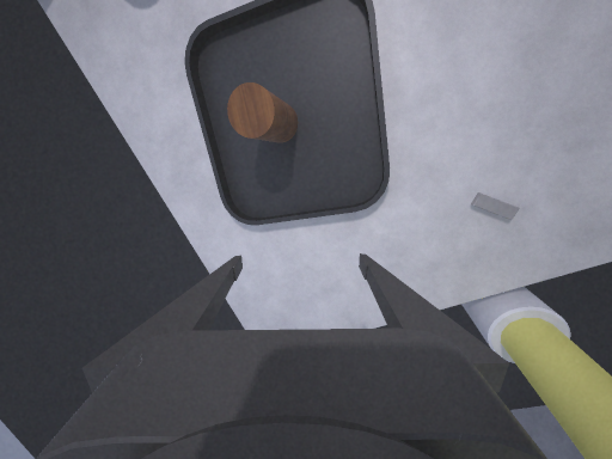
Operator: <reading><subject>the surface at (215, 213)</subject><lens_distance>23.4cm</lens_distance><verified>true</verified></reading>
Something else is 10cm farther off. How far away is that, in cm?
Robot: 33.4
